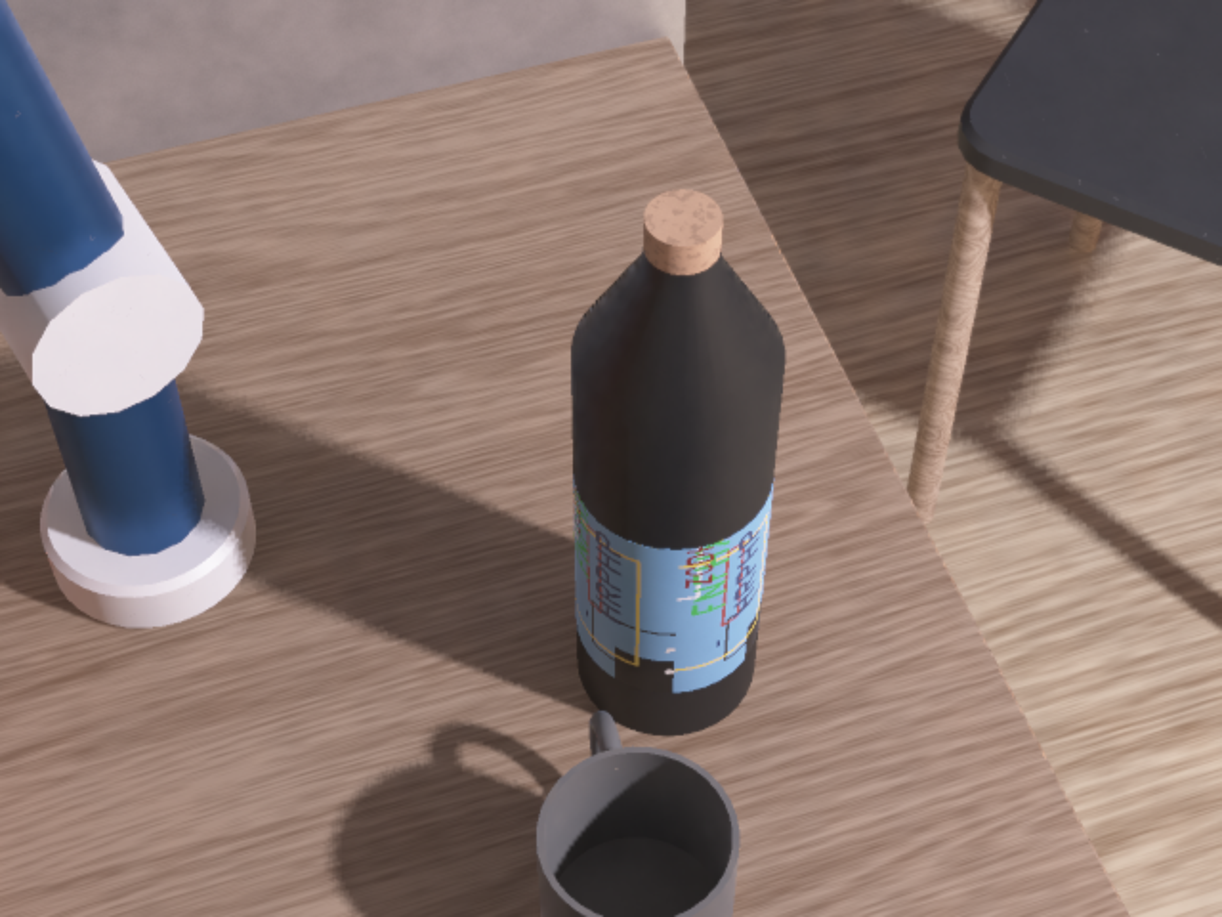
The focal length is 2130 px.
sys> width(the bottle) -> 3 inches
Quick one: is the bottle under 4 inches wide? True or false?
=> true
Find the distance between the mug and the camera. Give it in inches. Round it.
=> 35 inches
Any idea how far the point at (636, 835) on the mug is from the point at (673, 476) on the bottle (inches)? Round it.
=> 7 inches
